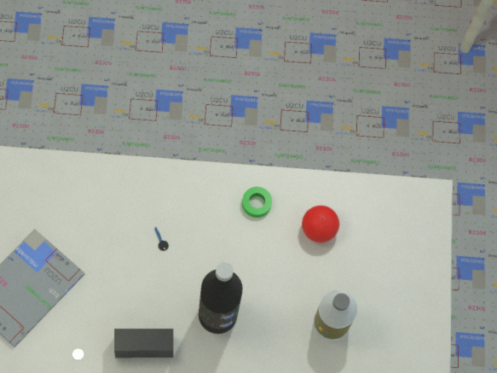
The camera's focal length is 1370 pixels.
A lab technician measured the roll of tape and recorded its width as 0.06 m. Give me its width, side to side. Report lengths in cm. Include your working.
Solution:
Real span = 6.0 cm (as stated)
There's nothing to calculate: the width is 6.0 cm.
